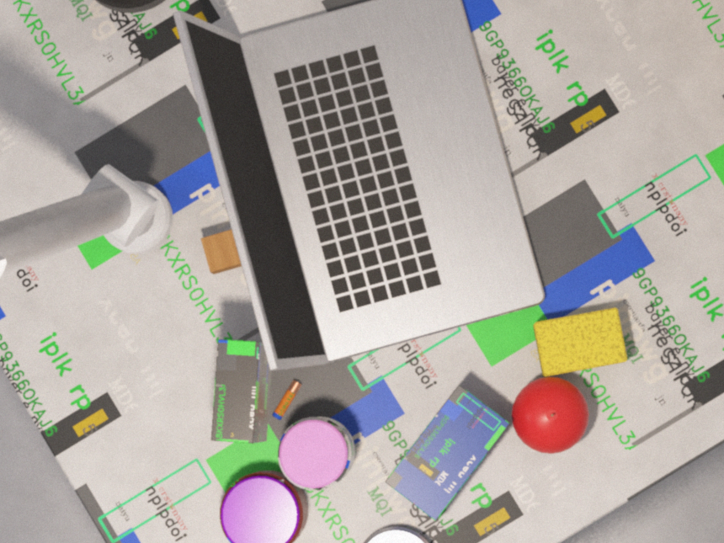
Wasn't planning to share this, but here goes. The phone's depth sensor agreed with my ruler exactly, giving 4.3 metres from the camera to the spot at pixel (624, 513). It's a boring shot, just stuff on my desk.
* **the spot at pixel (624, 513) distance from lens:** 4.3 metres
